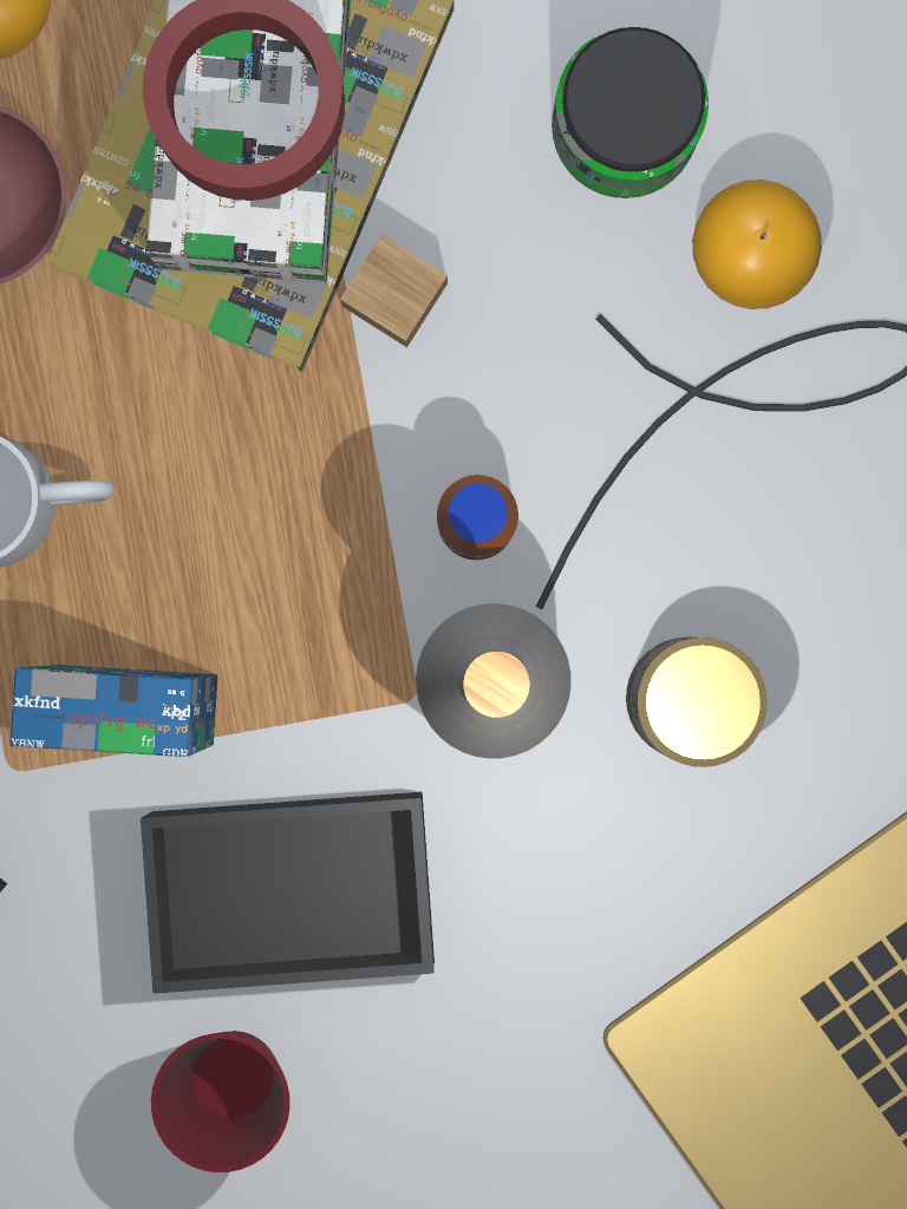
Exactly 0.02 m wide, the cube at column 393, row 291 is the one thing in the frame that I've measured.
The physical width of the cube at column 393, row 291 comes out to 0.02 m.
